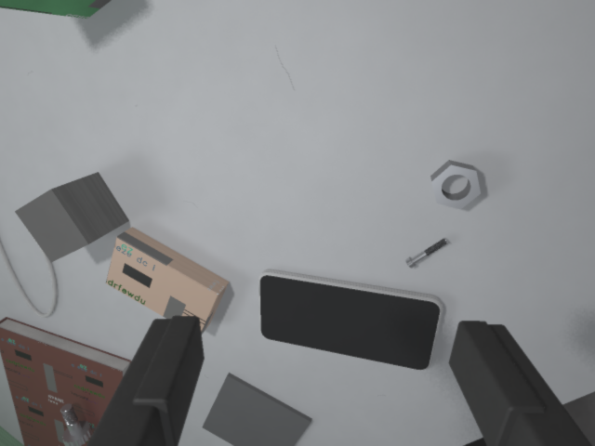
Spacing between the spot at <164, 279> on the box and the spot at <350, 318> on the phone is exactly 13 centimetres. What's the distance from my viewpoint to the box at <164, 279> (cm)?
about 26.1 cm
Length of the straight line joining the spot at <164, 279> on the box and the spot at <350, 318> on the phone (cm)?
13 cm
